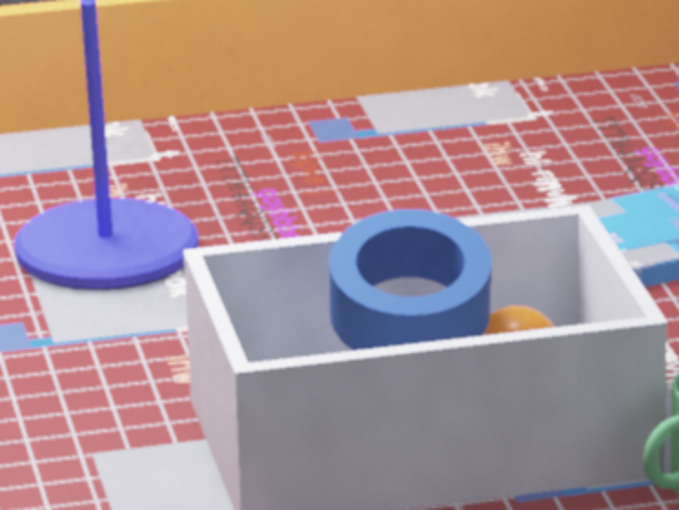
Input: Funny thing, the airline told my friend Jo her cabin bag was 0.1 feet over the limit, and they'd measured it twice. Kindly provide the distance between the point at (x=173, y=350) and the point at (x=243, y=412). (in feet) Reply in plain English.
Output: A string stretched from the point at (x=173, y=350) to the point at (x=243, y=412) would measure 1 foot.
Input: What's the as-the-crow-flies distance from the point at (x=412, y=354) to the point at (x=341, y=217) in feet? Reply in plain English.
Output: Measured in 3D, the distance from the point at (x=412, y=354) to the point at (x=341, y=217) is 1.6 feet.
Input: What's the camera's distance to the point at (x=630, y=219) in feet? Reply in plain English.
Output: The depth at the point at (x=630, y=219) is 9.7 feet.
